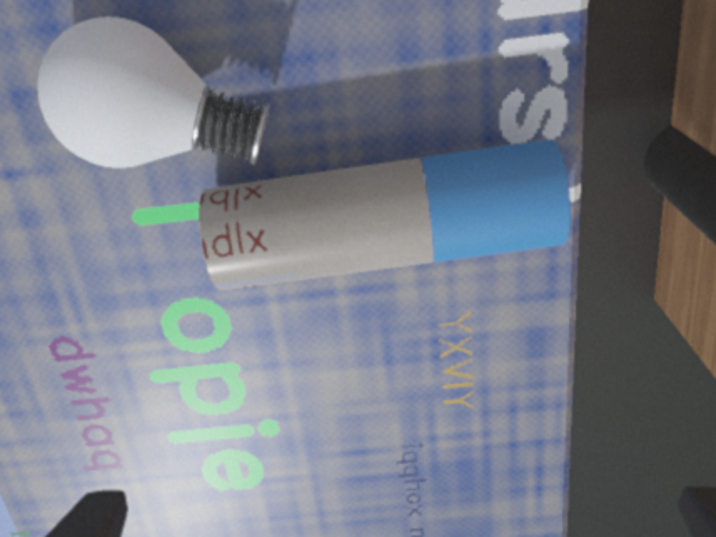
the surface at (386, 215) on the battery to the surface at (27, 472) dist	0.125 m
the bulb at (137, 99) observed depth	0.122 m
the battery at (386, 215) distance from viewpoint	0.138 m
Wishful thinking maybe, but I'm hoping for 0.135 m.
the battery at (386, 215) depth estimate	0.138 m
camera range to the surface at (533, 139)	0.153 m
